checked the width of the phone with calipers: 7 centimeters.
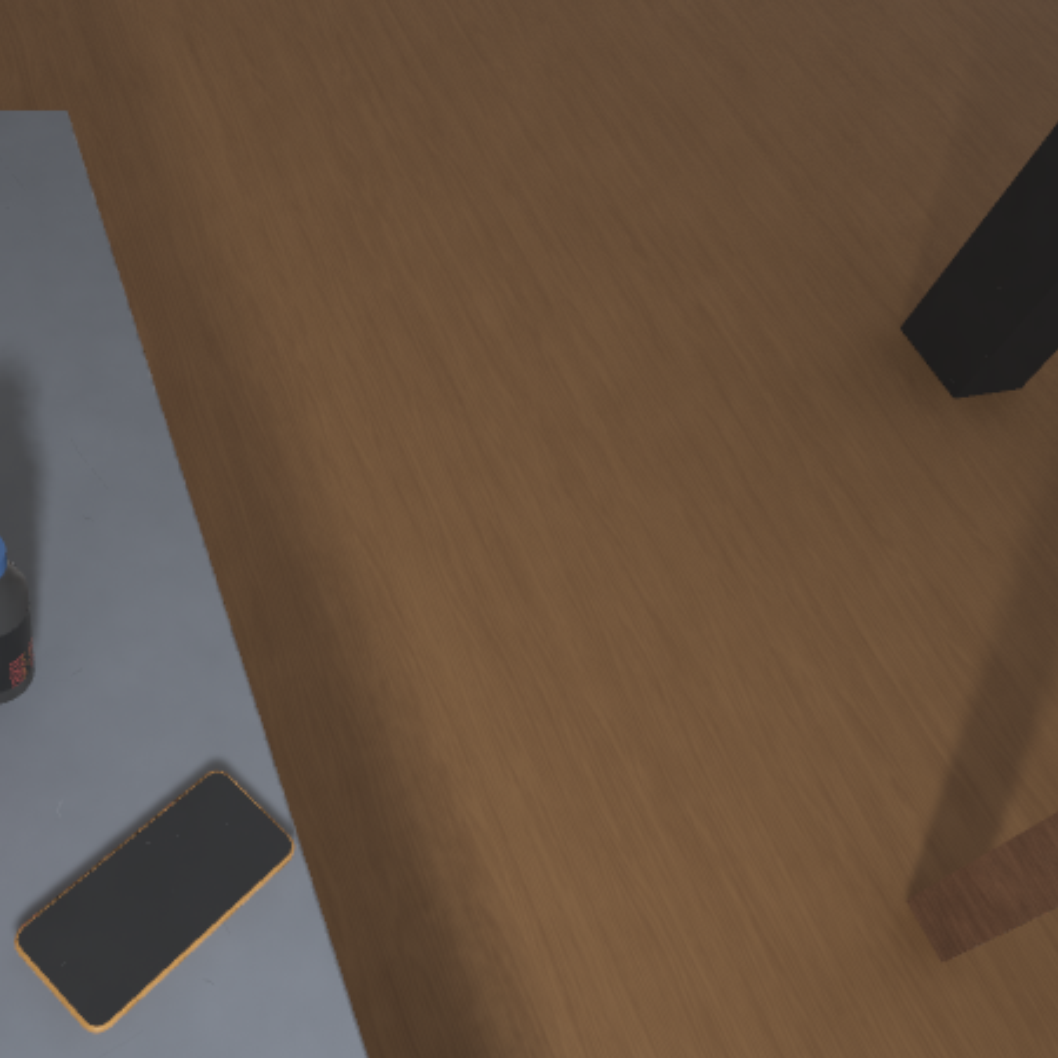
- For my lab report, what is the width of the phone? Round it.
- The answer is 7 centimeters.
